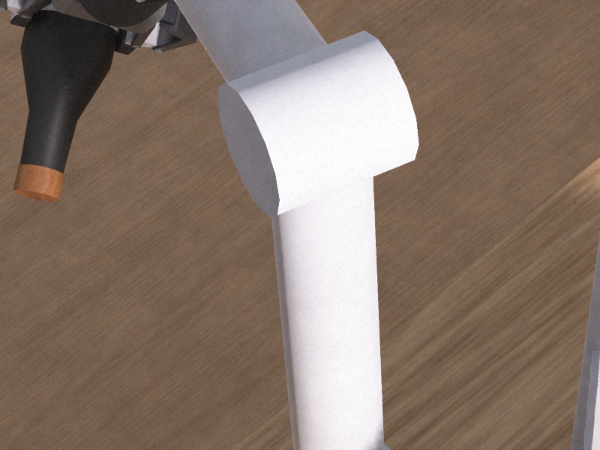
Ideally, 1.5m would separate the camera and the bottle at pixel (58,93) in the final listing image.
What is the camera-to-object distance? 1.36m or so.
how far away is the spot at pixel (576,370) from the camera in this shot About 1.38m.
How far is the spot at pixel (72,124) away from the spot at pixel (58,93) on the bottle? 0.02m
